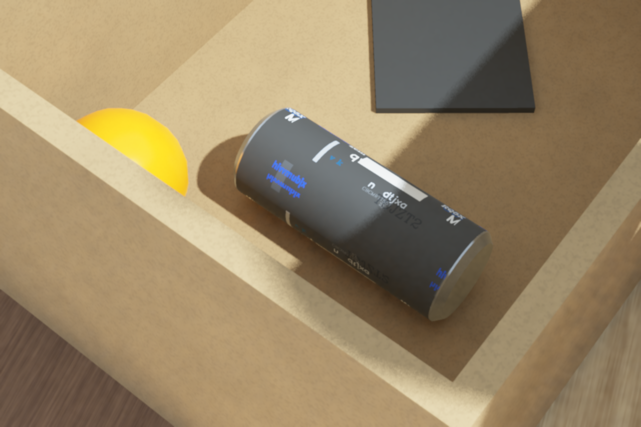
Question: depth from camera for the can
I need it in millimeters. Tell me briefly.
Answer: Maybe 522 millimeters.

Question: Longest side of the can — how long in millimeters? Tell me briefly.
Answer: around 139 millimeters

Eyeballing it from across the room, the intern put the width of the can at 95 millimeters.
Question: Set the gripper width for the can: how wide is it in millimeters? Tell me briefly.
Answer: My estimate is 52 millimeters.

